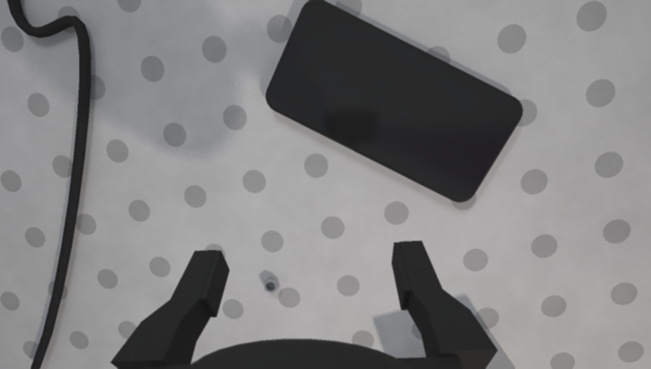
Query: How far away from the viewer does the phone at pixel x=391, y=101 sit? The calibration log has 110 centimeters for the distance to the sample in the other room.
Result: About 18.4 centimeters
